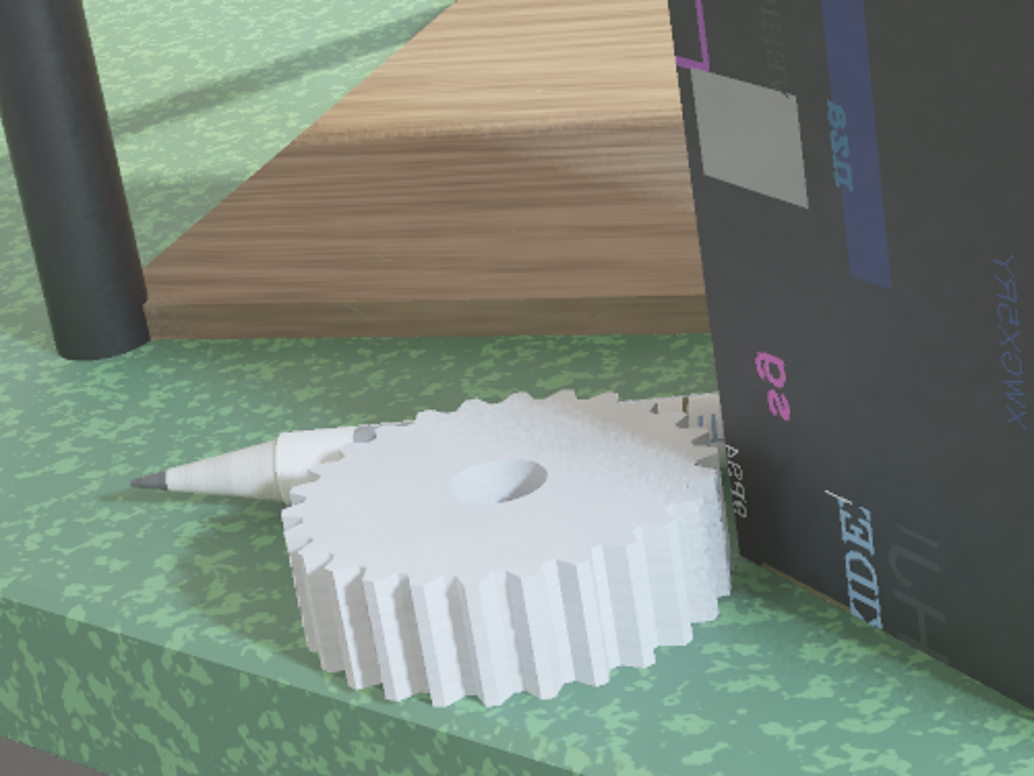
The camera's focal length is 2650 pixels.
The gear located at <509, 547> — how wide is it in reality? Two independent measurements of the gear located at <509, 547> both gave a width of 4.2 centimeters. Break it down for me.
True size ≈ 4.2 cm (your figure)
There's nothing to calculate: the width is 4.2 cm.
